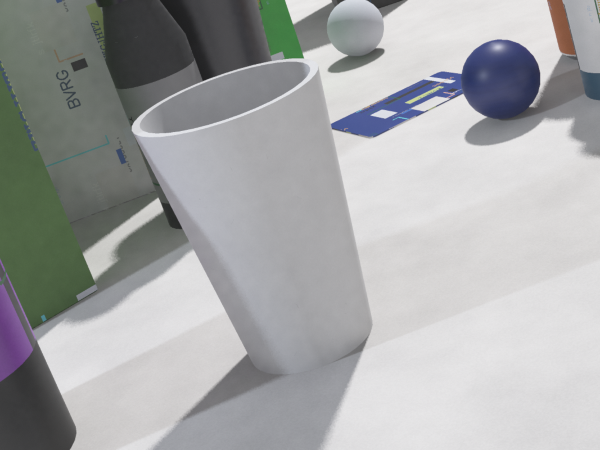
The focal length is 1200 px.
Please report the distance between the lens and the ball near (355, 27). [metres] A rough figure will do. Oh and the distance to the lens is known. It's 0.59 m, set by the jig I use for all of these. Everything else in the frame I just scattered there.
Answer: It's 0.59 m away.
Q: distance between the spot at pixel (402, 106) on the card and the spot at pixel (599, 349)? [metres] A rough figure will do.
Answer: I get 0.24 m.
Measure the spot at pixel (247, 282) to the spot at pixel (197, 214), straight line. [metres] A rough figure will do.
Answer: I get 0.02 m.
